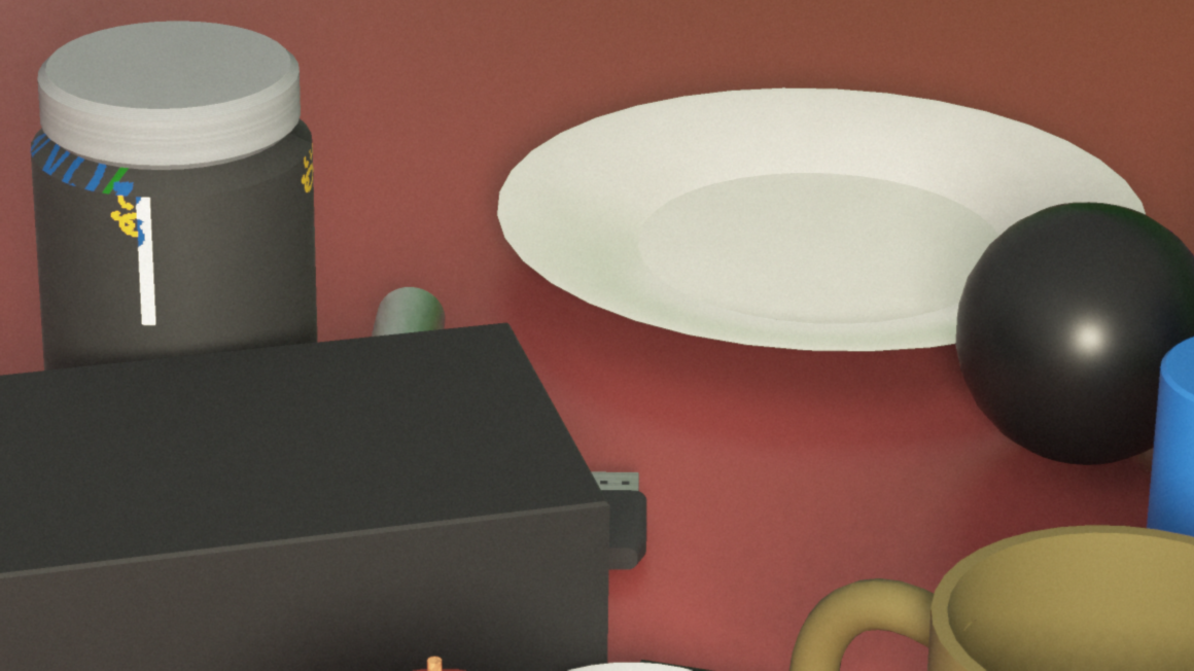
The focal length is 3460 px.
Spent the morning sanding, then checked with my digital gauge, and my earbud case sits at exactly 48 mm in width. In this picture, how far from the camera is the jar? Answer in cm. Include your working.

True size ≈ 6.5 cm
Edges: (34, 200), (313, 182)
Size in the image = sqrt((313 - 34)^2 + (200 - 182)^2) = 280 px
Distance from the camera = focal length * true size / size in the image = 3460 * 6.5 / 280 = 80.3 cm
